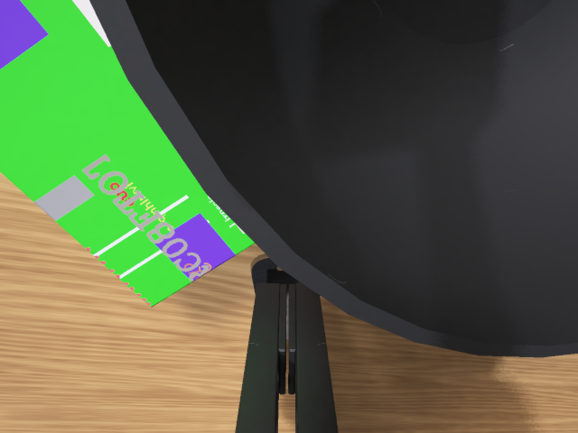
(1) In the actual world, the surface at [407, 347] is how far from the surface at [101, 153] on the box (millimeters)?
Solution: 143mm
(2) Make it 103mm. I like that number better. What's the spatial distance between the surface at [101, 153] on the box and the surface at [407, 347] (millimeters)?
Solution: 143mm
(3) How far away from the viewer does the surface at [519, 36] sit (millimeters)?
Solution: 111mm
